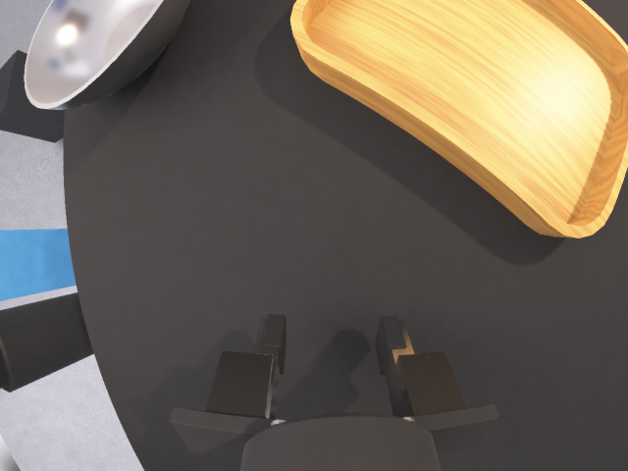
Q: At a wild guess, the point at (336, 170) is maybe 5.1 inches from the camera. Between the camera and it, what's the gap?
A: The depth of the point at (336, 170) is 5.7 inches.
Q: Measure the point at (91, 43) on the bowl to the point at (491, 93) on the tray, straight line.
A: The direct distance between the point at (91, 43) on the bowl and the point at (491, 93) on the tray works out to 10.7 inches.
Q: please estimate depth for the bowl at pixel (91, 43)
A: In camera coordinates, the bowl at pixel (91, 43) has a depth of 6.2 inches.
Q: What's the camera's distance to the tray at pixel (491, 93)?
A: The tray at pixel (491, 93) has a depth from the camera of 5 inches.
